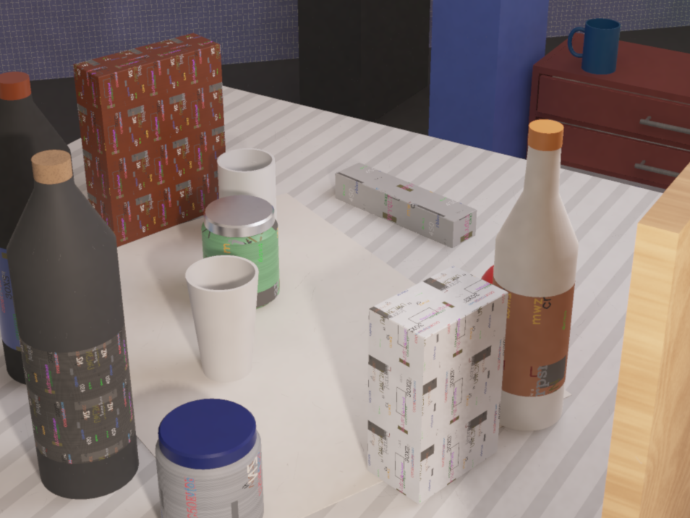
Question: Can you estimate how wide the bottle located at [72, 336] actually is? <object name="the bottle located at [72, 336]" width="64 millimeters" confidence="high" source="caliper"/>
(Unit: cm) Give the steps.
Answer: Actual span = 6.4 cm (given)
No estimate is needed, so the answer is 6.4 cm.
